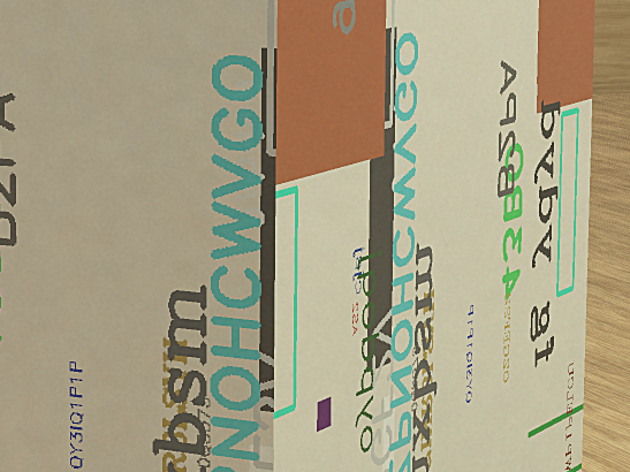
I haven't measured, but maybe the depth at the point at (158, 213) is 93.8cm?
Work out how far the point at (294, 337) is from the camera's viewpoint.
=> 32.5cm
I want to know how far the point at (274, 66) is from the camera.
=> 31.6cm
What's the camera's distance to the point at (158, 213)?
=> 32.5cm
